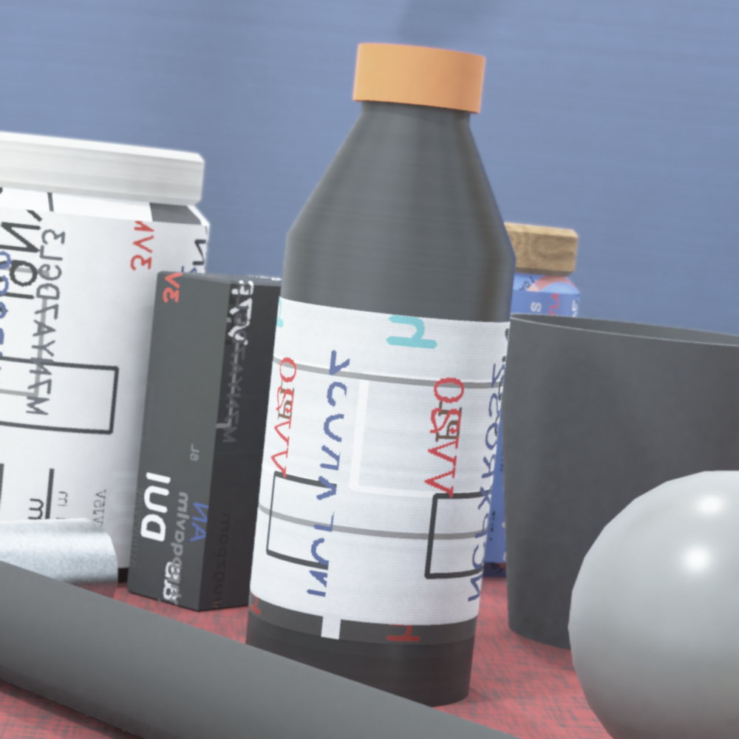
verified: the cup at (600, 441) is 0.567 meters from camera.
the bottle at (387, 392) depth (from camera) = 0.486 meters.
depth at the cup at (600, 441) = 0.567 meters.
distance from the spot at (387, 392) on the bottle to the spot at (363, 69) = 0.077 meters.
